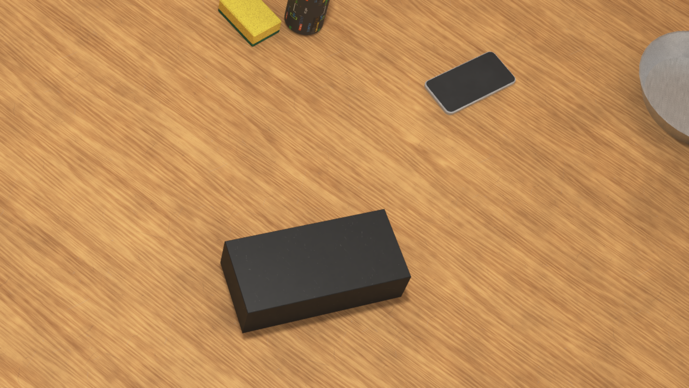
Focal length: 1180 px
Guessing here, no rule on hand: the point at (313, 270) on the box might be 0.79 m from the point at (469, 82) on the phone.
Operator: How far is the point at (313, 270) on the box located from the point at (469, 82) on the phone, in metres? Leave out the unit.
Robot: 0.49
